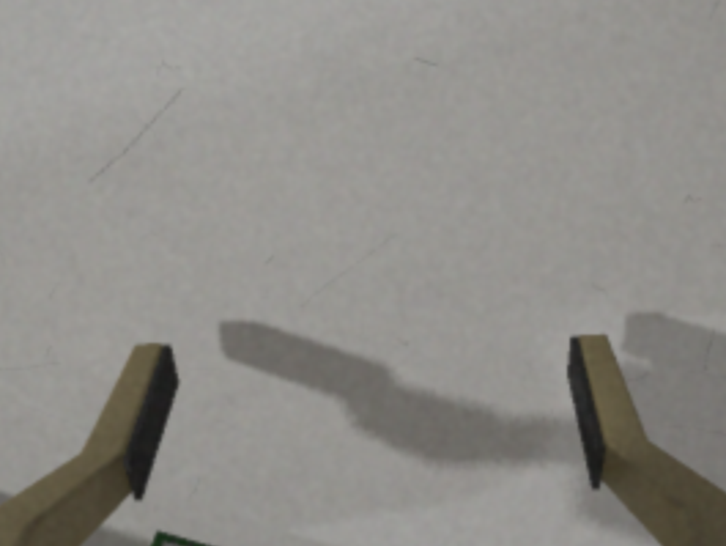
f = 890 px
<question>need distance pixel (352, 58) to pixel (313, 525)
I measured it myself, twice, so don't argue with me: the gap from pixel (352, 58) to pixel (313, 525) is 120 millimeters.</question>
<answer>120 millimeters</answer>
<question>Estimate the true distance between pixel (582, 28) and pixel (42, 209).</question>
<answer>105 millimeters</answer>
